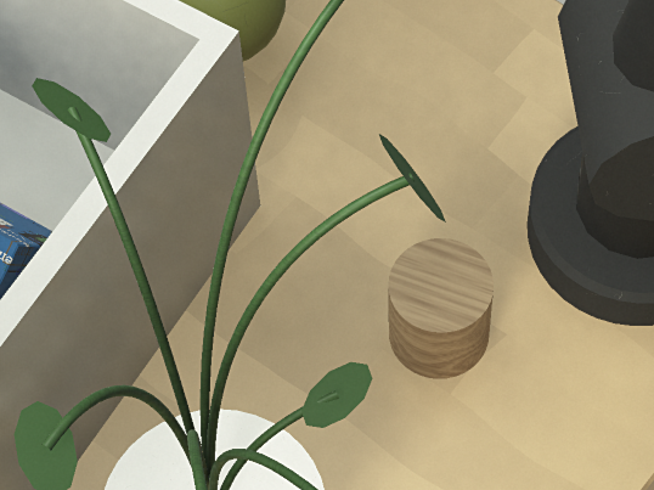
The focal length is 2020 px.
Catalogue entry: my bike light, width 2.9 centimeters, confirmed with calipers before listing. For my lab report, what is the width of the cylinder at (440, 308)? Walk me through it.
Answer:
Distance from the camera ≈ 100.5 cm
Opposite edges: (389, 308), (490, 308)
Size in pixels = 490 − 389 = 101 px
Physical size = distance from the camera × size in pixels / focal length = 100.5 × 101 / 2020 = 5.0 cm
